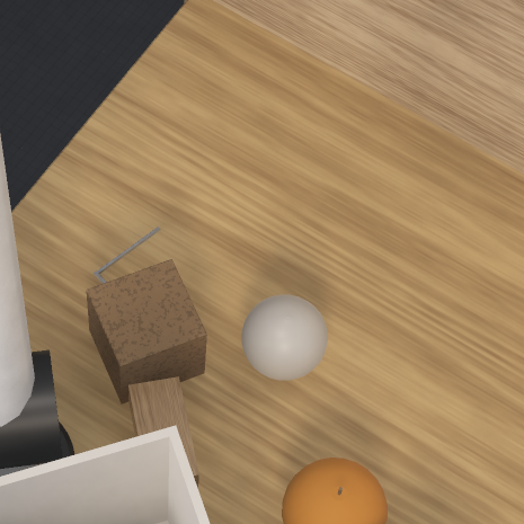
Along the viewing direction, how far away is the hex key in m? I'd estimate 1.39 meters.
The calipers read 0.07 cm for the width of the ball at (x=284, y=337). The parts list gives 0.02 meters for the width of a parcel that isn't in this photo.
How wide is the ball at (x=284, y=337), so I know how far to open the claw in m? I think there's been a mix-up: it looks like 0.07 meters, not 0.07 cm.
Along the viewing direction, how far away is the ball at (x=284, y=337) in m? That's 1.29 meters.
